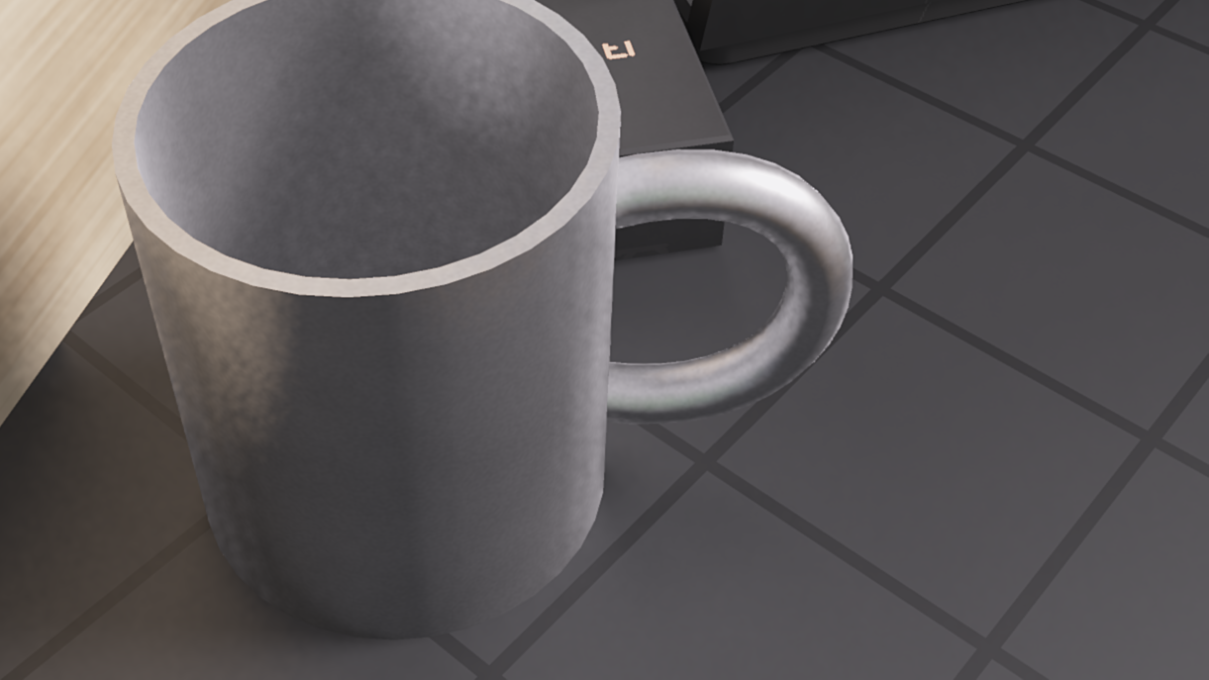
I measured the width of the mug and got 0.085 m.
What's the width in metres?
0.085

